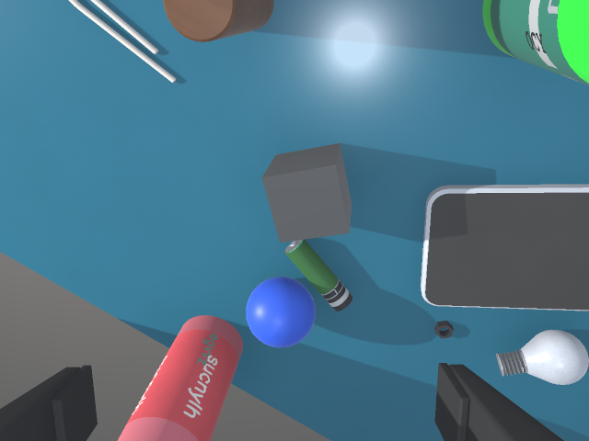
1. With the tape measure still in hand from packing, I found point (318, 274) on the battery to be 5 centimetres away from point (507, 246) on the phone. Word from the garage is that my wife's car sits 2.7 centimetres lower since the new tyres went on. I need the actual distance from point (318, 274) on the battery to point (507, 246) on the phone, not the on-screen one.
5 centimetres
